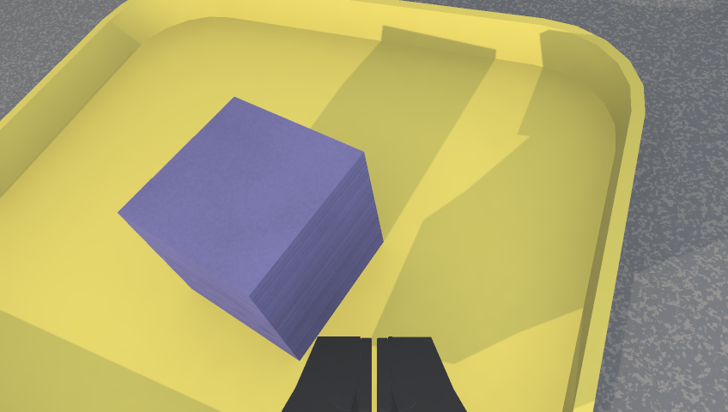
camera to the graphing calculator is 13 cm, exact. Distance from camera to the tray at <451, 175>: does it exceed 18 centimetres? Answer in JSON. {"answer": false}
